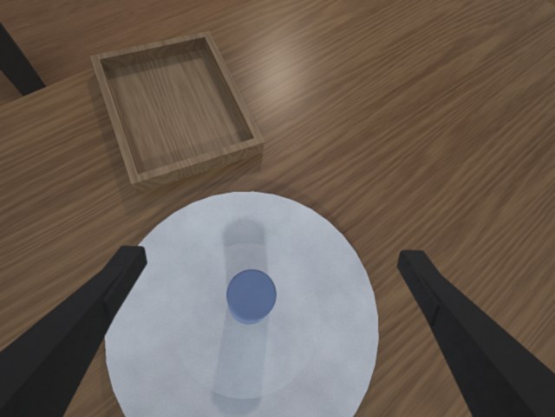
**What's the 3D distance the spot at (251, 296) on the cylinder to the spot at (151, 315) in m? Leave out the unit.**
0.082

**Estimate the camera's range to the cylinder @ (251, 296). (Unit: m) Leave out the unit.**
0.21

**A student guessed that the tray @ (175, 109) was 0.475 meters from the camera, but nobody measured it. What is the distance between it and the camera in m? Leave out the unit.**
0.316

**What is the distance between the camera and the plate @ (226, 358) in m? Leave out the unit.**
0.236

